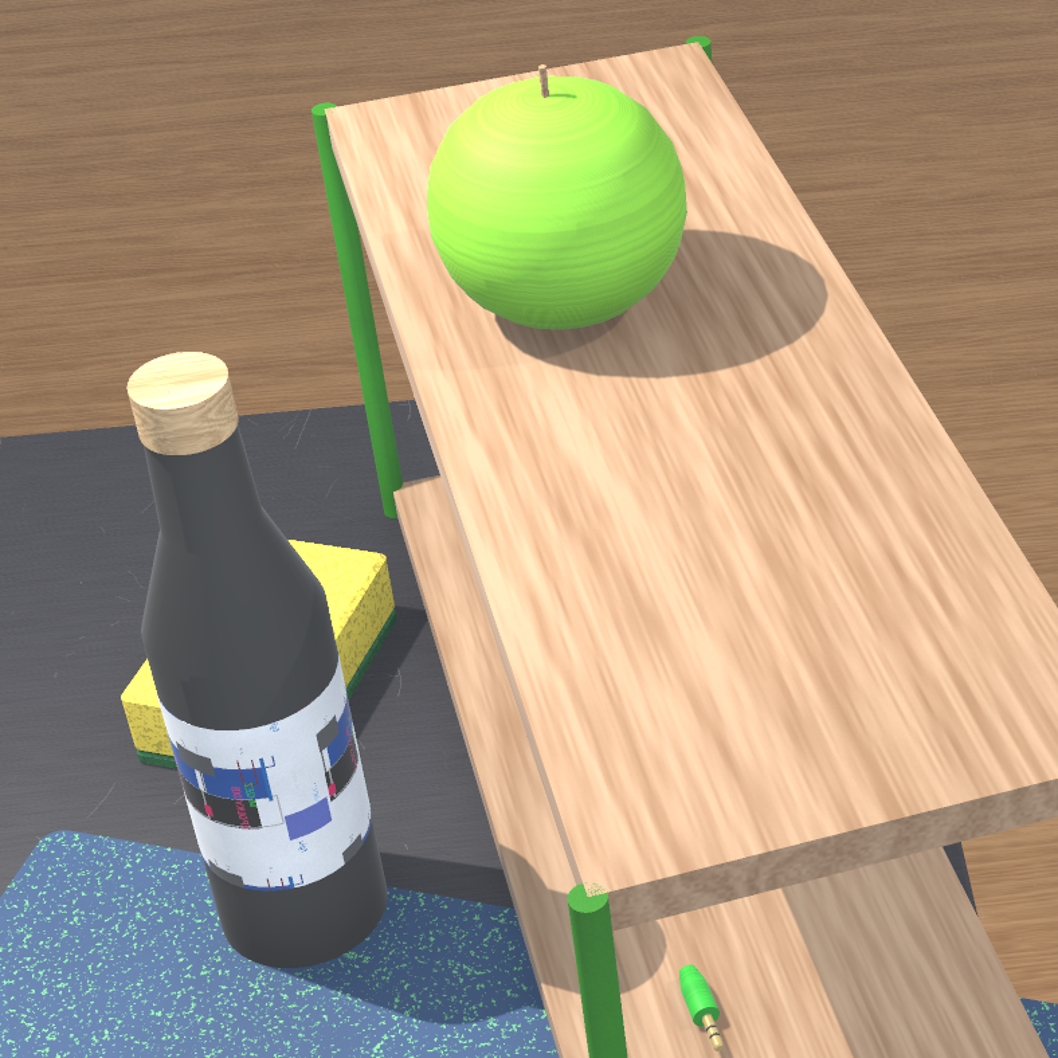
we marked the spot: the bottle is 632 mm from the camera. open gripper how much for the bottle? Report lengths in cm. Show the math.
Depth ≈ 63.2 cm (given)
Edge pixels: (153, 678), (334, 639)
Span in pixels = √((334 - 153)² + (678 - 639)²) = 185 px
Focal length ≈ 2320 px
Real span = depth × span in pixels / focal length = 63.2 × 185 / 2320 = 5.0 cm
